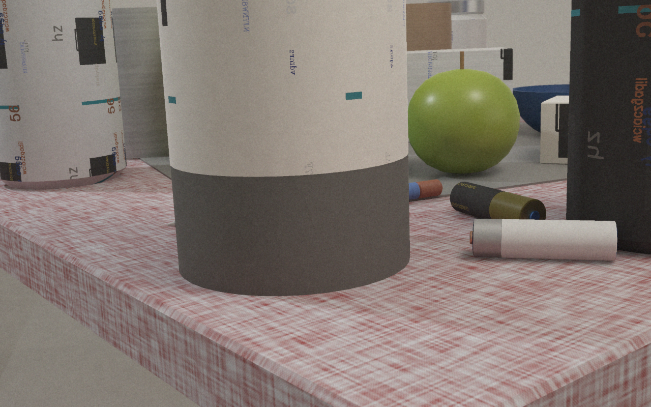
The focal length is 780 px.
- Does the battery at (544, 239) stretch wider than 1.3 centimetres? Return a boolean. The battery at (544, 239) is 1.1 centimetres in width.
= false
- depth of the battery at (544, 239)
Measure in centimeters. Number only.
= 22
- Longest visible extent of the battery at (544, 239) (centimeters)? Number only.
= 4
